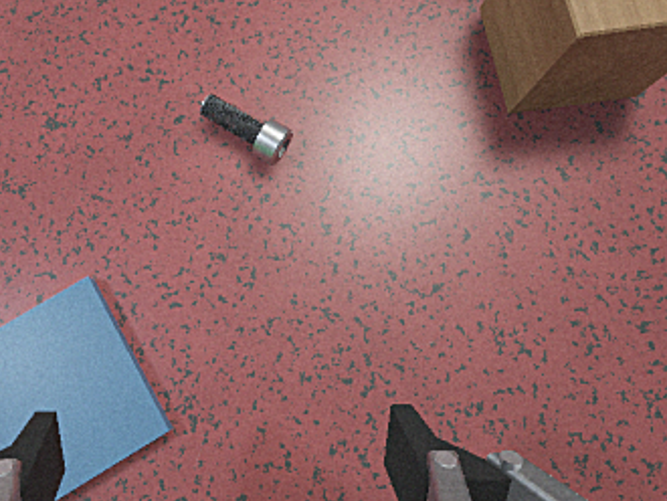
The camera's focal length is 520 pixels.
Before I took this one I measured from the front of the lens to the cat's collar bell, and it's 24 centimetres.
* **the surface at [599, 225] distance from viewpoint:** 26 centimetres
